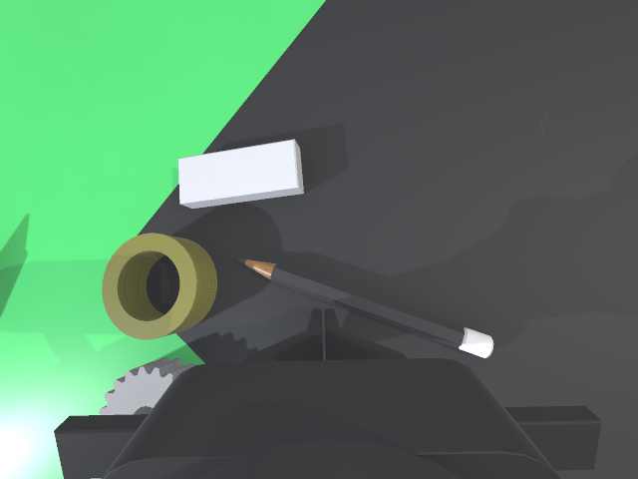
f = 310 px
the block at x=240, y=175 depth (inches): 5.8
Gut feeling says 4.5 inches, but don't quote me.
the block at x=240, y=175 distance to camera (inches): 5.8
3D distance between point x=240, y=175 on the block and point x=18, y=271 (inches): 5.8
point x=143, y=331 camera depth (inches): 5.5
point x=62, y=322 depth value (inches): 6.7
